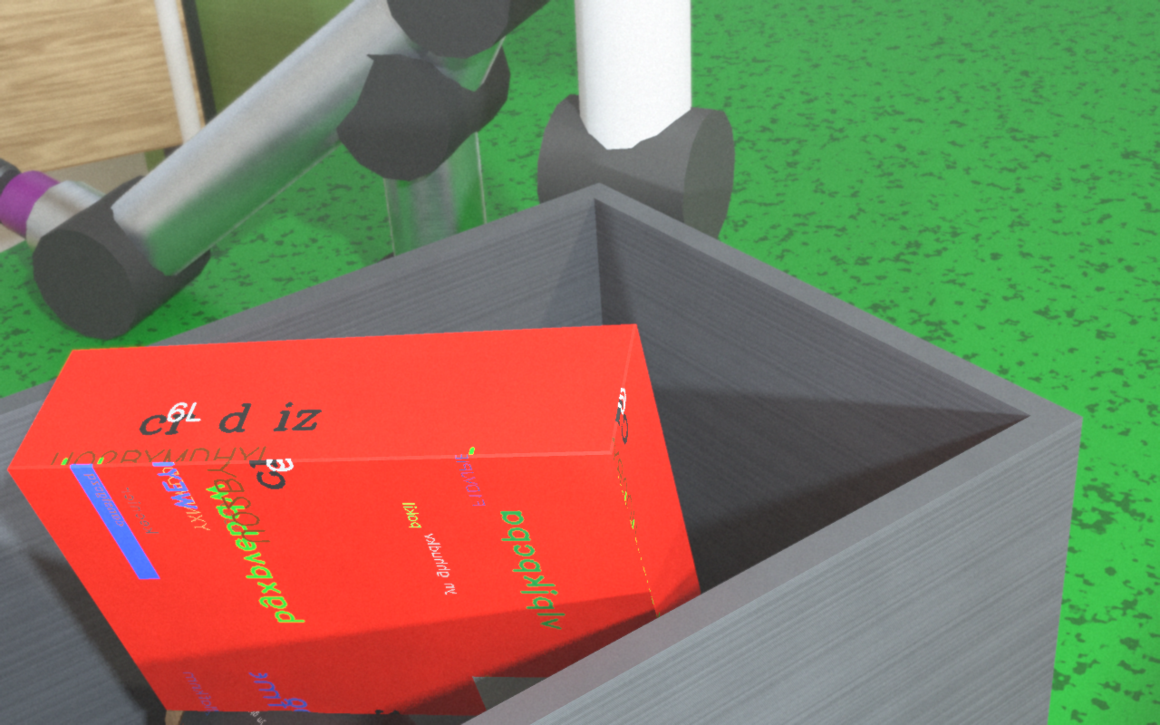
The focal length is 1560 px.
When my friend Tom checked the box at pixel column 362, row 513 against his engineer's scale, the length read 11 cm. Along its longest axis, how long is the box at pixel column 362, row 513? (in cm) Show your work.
Physical size: about 11.0 cm (as stated)
There's nothing to calculate: the length is 11.0 cm.
